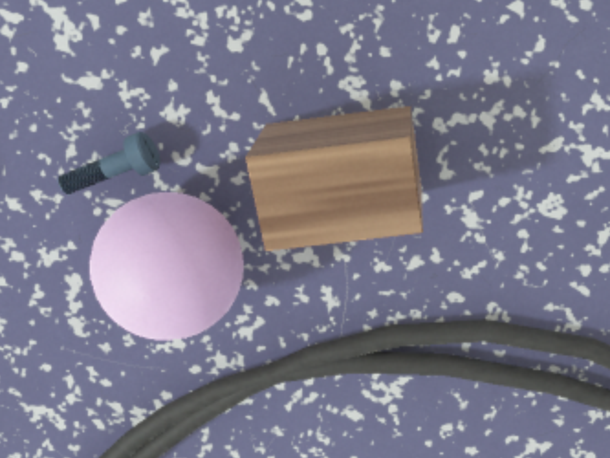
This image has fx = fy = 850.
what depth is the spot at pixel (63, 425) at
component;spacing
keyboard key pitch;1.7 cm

Approximately 28.4 cm

